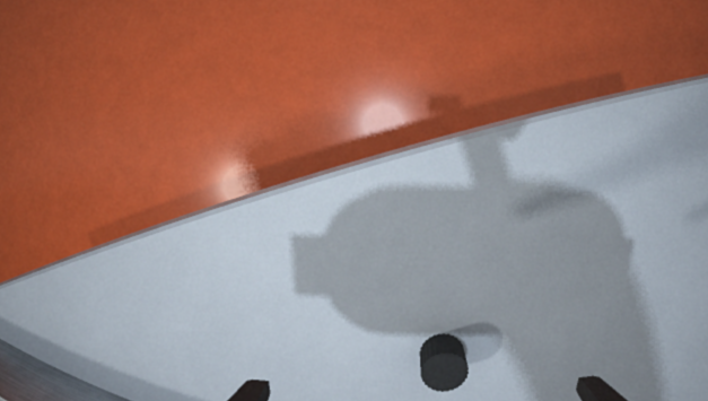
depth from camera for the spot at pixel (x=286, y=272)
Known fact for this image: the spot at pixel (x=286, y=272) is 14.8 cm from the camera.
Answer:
14.8 cm.
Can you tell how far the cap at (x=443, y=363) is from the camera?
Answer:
13.4 cm.
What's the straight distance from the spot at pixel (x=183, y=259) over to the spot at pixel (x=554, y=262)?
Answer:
13.7 cm.
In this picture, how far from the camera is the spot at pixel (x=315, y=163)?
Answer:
93.7 cm.
